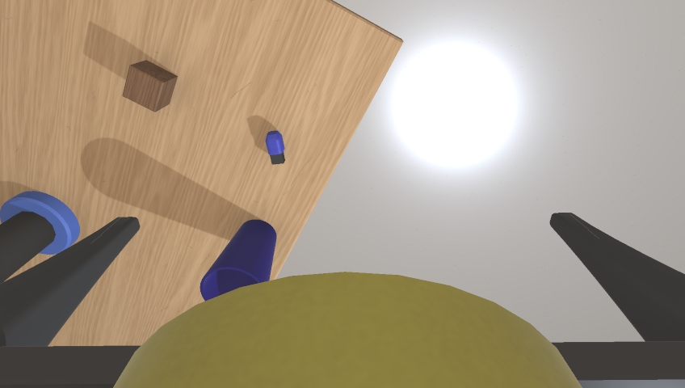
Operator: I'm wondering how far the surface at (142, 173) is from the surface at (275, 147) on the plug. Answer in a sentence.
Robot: My estimate is 18.2 cm.
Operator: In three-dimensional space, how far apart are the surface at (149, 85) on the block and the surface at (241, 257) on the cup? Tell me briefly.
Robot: Straight line: 19.9 cm.
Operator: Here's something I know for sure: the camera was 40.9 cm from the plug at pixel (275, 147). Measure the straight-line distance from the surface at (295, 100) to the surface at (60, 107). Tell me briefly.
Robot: 27.1 cm
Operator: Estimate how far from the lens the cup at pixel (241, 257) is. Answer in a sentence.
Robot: The depth is 39.9 cm.
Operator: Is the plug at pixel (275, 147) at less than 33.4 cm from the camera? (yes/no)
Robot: no
